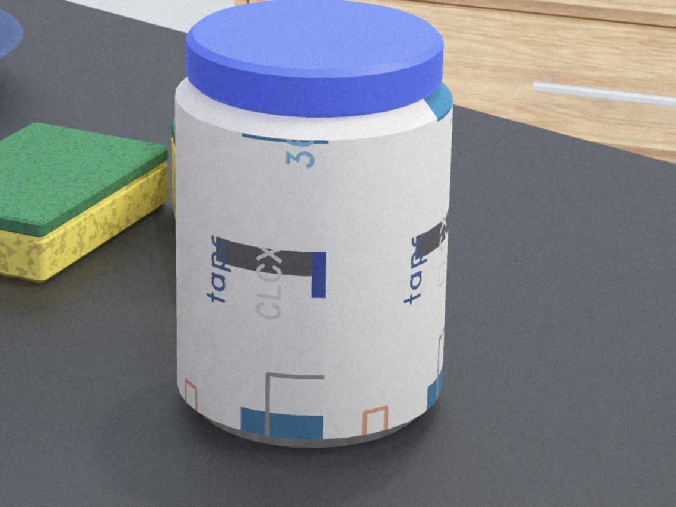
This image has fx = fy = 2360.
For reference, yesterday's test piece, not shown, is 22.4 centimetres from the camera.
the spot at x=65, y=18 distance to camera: 116.5 centimetres
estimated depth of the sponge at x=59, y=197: 86.4 centimetres
